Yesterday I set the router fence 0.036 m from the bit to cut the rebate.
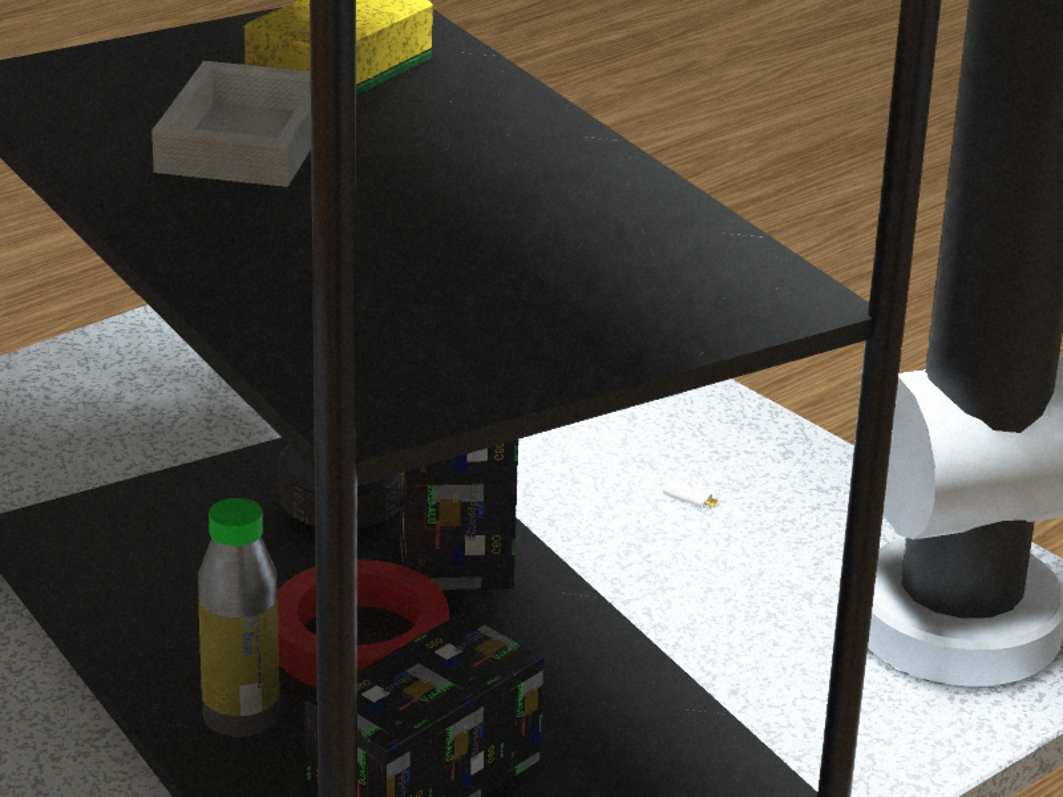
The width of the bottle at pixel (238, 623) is 0.04 m.
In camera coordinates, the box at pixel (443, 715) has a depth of 1.46 m.
